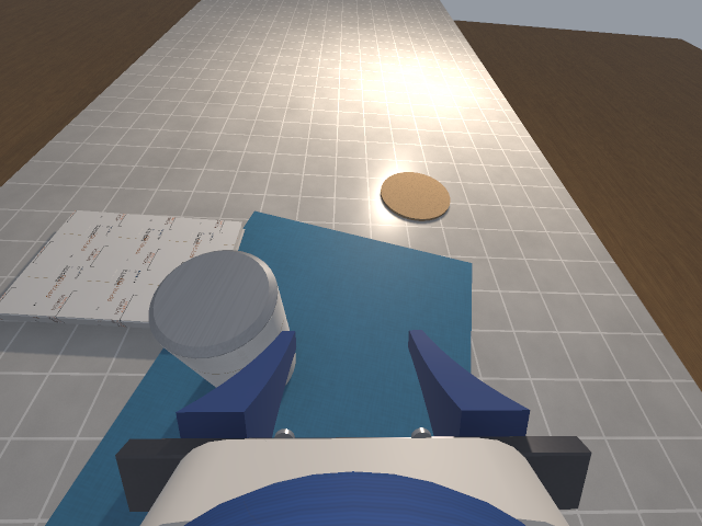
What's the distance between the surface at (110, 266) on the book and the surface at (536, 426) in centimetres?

approximately 41.6 centimetres

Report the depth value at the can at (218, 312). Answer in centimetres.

approximately 14.8 centimetres

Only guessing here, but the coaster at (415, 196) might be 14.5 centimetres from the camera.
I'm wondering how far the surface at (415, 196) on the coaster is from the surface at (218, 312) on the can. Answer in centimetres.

approximately 31.2 centimetres

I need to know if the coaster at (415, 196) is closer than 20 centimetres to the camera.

no

